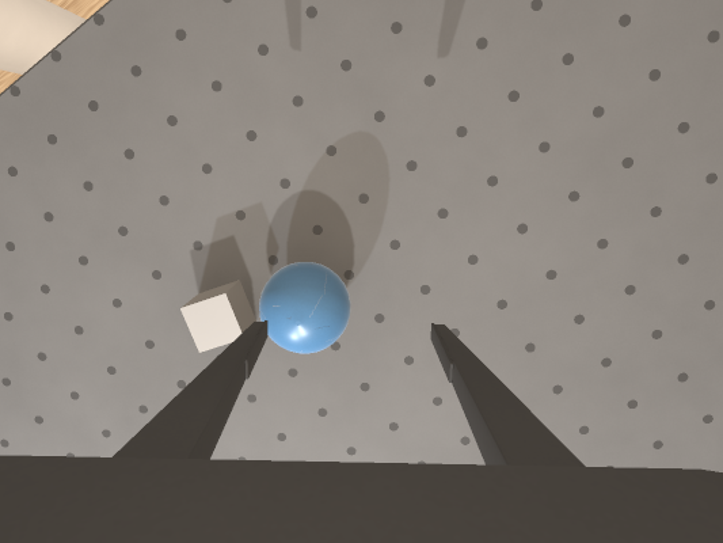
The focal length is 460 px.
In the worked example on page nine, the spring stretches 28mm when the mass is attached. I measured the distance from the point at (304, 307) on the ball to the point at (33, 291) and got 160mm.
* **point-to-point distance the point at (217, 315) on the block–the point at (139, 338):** 63mm.
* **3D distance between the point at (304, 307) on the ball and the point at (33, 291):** 160mm.
